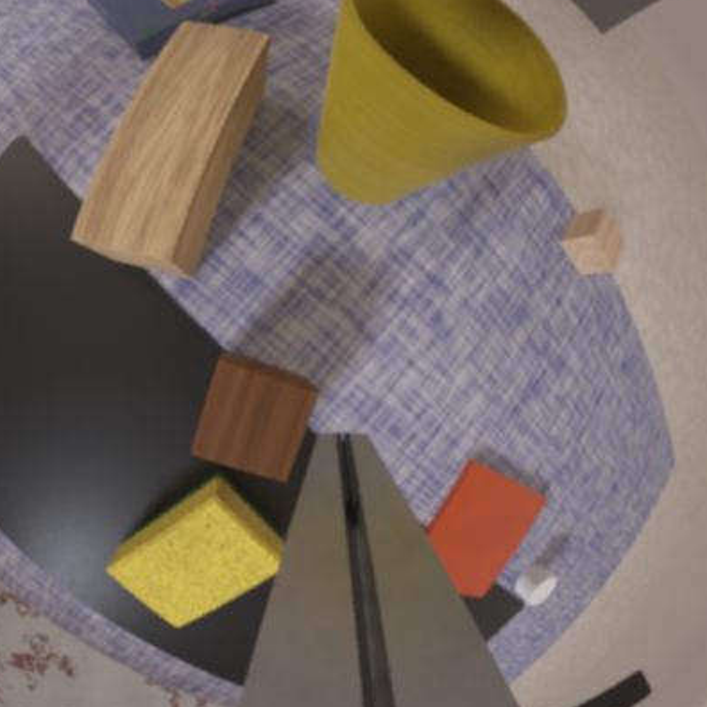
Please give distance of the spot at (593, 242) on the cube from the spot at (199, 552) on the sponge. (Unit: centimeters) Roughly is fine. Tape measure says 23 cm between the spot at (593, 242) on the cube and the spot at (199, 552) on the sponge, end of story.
It's 23 cm, as stated.

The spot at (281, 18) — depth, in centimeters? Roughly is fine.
That's 12 cm.

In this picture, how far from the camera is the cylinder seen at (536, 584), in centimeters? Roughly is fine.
The camera is 17 cm from the cylinder seen at (536, 584).

